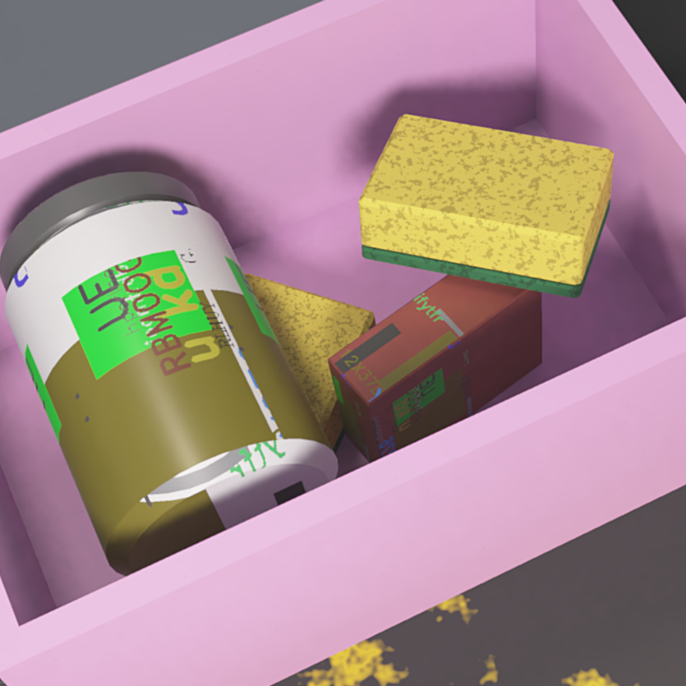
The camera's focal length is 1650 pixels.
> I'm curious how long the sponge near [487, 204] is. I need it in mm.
Roughly 91 mm at its longest.
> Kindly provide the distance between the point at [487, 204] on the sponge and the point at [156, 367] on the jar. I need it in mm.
Roughly 137 mm in a straight line.
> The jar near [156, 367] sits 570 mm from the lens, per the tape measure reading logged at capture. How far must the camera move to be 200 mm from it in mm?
That comes to 370 mm.
